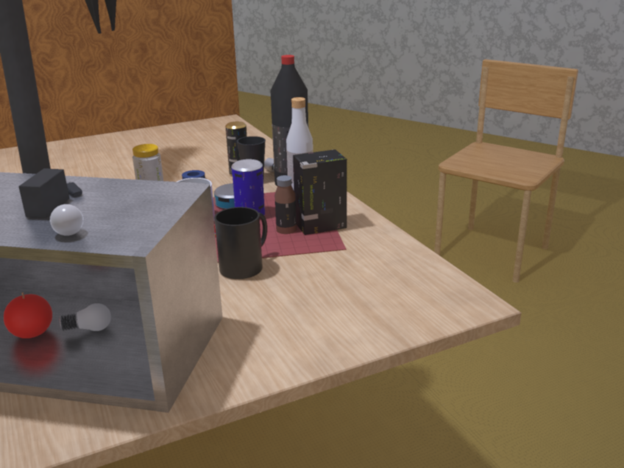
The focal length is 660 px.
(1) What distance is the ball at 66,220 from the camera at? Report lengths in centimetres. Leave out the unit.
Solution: 81.8
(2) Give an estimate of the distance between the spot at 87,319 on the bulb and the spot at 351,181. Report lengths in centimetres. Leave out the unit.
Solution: 304.2
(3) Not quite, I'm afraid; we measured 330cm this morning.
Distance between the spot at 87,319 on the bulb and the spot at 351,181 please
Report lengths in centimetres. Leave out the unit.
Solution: 330
